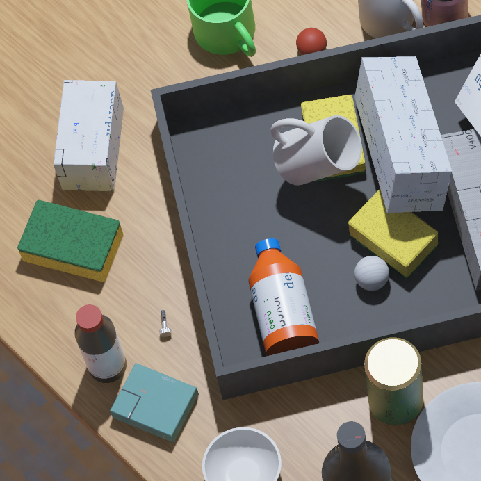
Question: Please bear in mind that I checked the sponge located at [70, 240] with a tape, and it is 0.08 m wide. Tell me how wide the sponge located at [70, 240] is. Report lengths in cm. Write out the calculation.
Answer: Physical span: about 8.0 cm (given)
No estimate is needed, so the answer is 8.0 cm.
